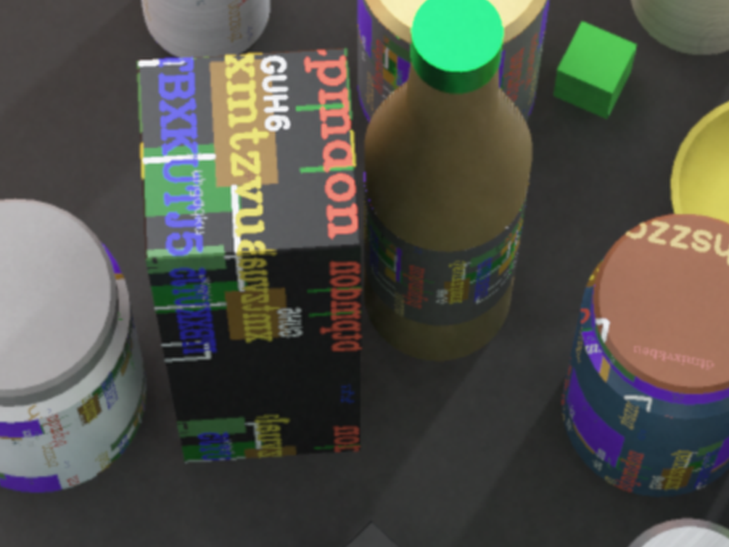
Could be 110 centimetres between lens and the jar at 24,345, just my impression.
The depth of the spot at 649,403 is 94.8 centimetres.
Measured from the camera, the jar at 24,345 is 94.6 centimetres away.
